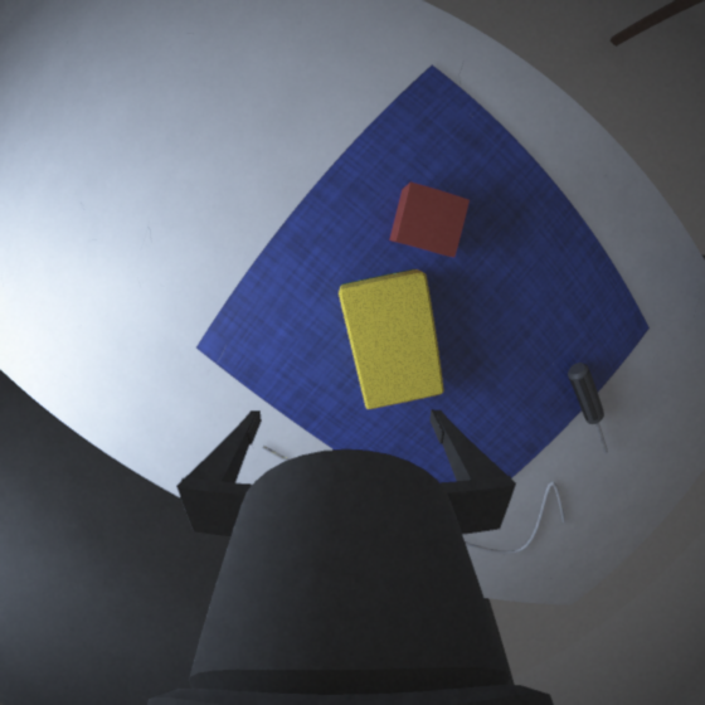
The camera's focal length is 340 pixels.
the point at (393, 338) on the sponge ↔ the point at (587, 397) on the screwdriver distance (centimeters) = 20.9
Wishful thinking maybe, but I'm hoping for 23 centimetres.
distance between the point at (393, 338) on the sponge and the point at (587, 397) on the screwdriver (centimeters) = 20.9
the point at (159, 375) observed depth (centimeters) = 30.1
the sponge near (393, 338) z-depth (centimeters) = 25.3
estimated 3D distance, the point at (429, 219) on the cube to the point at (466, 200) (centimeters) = 3
